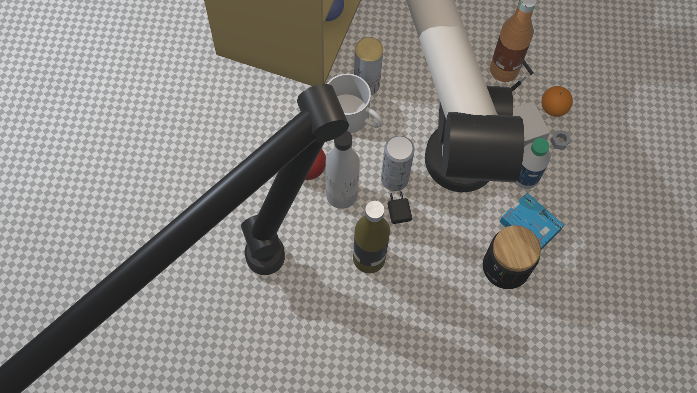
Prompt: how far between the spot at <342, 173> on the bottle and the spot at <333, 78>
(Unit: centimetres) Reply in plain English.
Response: I'd say 24.3 cm.

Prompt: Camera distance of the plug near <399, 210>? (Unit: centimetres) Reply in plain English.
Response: Depth: 161.3 cm.

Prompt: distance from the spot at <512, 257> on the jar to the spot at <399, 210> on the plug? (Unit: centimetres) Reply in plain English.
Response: Close to 23.8 cm.

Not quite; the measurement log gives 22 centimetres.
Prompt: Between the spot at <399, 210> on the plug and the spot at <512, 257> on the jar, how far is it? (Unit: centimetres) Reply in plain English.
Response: Based on your figure, 22 cm.

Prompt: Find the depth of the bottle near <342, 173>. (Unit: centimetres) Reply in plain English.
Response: It's 138.5 cm away.

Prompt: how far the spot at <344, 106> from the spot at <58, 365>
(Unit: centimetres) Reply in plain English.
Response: It comes to 66 cm.

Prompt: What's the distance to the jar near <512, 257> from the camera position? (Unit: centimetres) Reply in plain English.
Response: It's 137.4 cm away.

